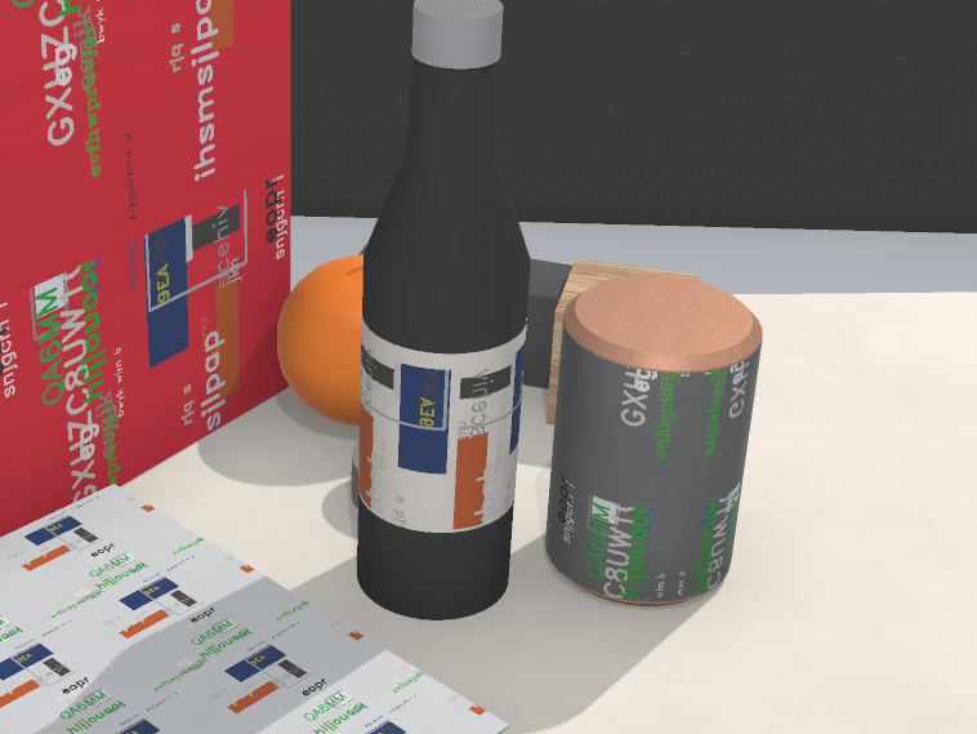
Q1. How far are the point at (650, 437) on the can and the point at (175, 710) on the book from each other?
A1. My estimate is 0.196 meters.

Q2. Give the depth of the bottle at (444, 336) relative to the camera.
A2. Roughly 0.635 meters.

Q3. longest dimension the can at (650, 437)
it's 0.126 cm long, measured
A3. About 0.126 meters, going by the photo. Is 0.126 cm a typo?

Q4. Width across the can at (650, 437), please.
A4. It's about 0.071 meters across.

